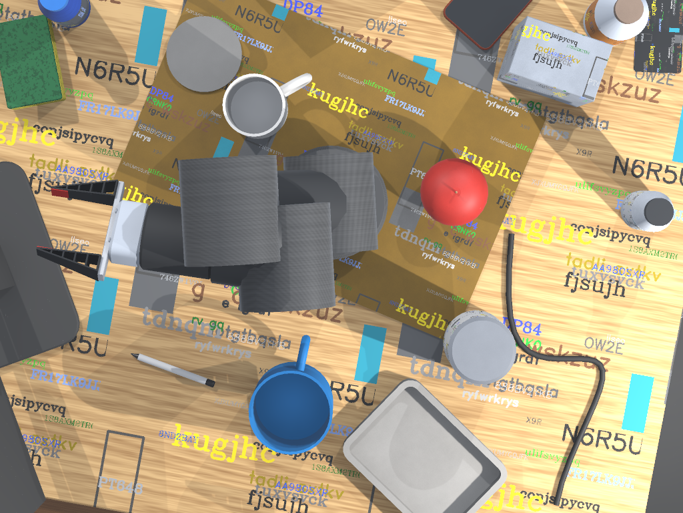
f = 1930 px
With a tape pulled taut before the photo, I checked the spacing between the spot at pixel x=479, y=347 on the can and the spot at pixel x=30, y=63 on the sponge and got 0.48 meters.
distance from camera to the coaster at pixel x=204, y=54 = 1.77 meters
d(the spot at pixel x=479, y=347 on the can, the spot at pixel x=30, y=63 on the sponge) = 0.48 meters
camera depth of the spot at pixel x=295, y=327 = 1.79 meters
